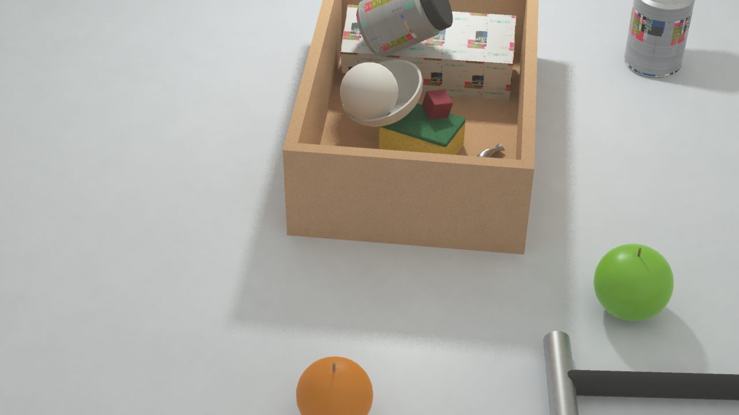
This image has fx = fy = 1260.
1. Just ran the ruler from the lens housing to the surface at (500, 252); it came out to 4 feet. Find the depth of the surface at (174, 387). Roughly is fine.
4 feet
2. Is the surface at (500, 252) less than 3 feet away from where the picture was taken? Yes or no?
no
